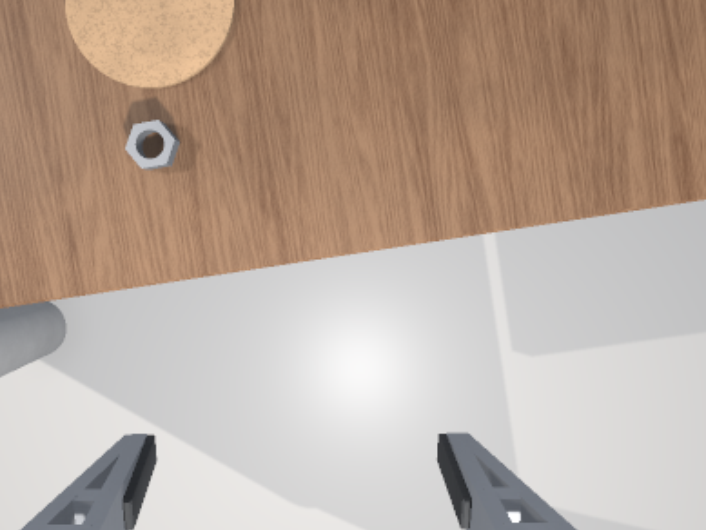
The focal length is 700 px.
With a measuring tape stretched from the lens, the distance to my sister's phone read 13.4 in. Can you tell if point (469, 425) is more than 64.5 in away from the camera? No
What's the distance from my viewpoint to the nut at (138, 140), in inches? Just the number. 15.6
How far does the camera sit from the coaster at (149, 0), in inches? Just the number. 15.6
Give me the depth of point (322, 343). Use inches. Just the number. 42.6
